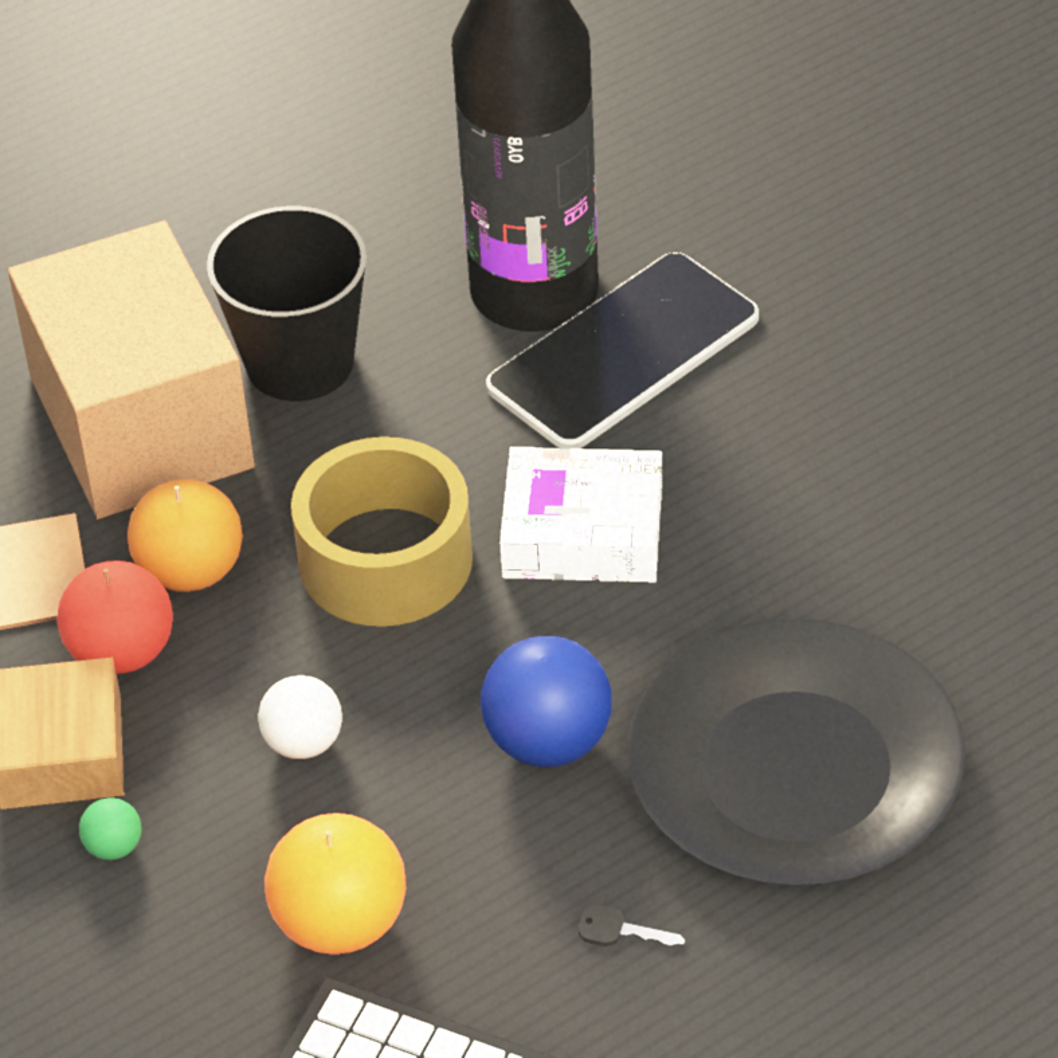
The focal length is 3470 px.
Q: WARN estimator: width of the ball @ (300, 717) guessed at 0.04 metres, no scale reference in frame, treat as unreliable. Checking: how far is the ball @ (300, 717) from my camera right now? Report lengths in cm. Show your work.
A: Real size: about 4.2 cm
Edge pixels: (259, 717), (341, 717)
Apparent size = 341 - 259 = 82 px
Distance = focal length * real size / apparent size = 3470 * 4.2 / 82 = 177.7 cm
